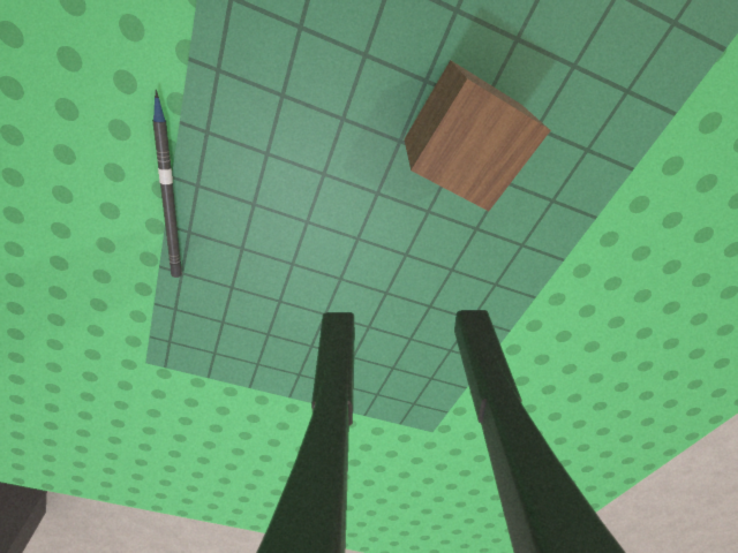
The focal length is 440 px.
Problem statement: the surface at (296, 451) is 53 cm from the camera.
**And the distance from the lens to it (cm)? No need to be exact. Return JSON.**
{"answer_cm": 53}

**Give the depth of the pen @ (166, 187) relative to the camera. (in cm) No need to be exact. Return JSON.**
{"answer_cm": 32}

